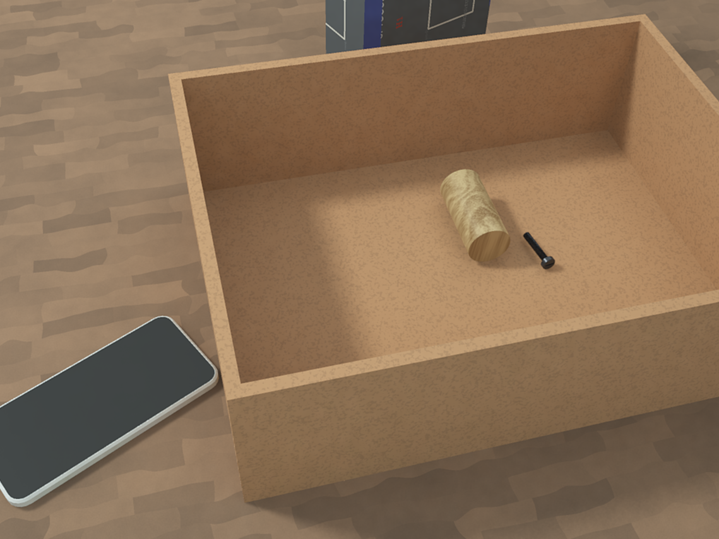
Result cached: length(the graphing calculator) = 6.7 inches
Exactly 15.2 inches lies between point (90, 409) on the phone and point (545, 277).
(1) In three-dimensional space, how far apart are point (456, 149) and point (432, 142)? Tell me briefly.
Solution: 1.2 inches
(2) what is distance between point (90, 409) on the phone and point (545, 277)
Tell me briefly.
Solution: The answer is 15.2 inches.
